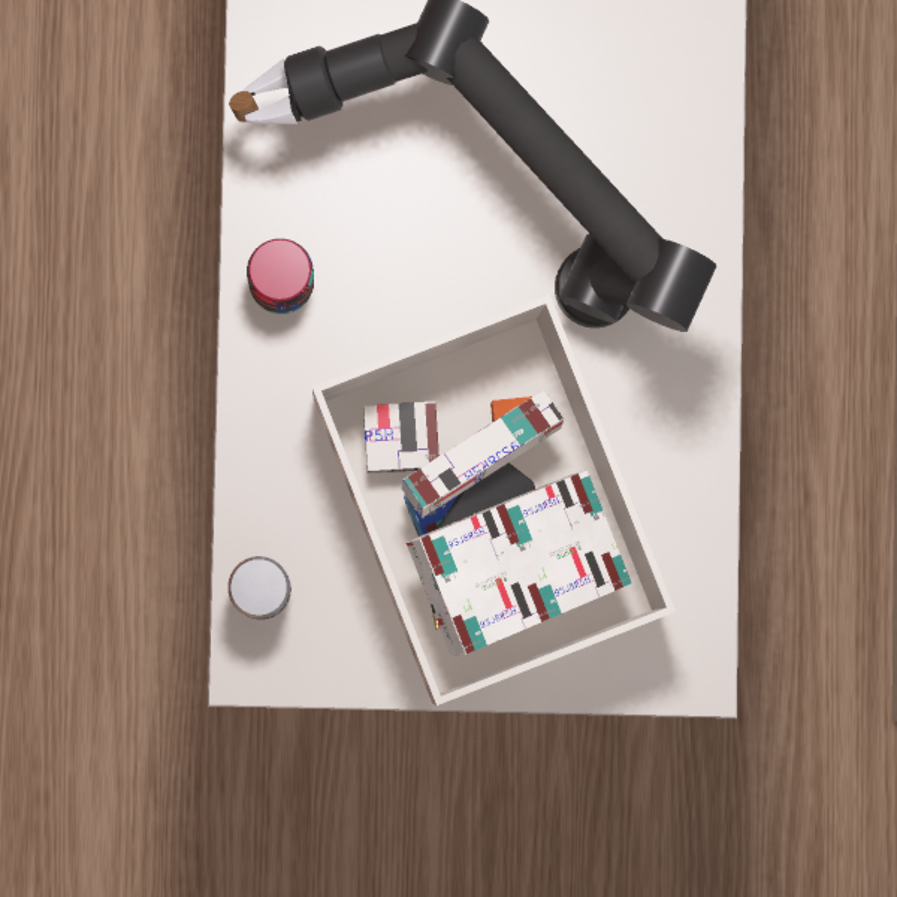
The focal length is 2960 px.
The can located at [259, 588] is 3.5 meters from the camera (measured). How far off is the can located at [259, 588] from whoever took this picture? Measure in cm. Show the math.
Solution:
Depth = 350.0 cm, as given
There's nothing to calculate: the depth is 350.0 cm.
